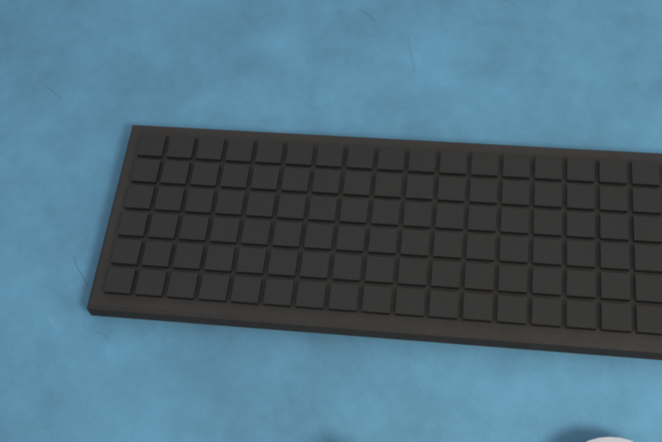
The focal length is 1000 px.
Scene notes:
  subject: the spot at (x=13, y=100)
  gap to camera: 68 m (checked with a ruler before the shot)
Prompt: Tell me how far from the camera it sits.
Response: 68 m can't be right. It looks like about 68.1 cm.

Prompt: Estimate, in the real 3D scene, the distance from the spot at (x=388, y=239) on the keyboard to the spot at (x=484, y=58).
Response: 15.9 cm.

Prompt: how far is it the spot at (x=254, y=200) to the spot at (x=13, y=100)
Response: 19.7 cm.

